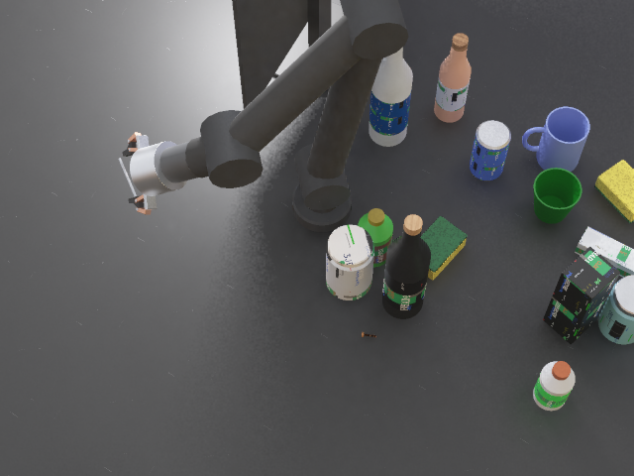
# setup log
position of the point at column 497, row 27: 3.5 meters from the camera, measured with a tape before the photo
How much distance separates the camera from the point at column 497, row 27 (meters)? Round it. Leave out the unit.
3.5
